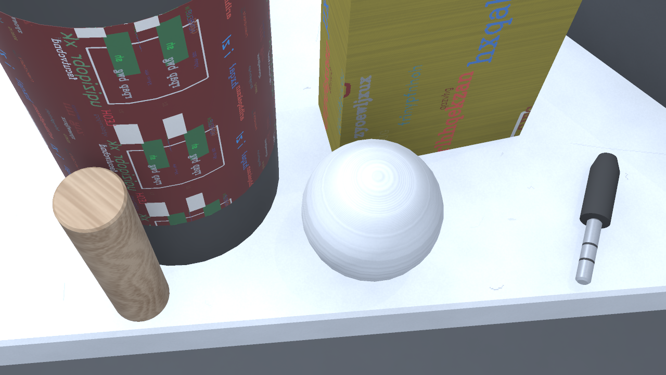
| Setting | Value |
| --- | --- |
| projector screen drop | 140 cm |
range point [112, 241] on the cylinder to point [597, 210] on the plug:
20.2 cm
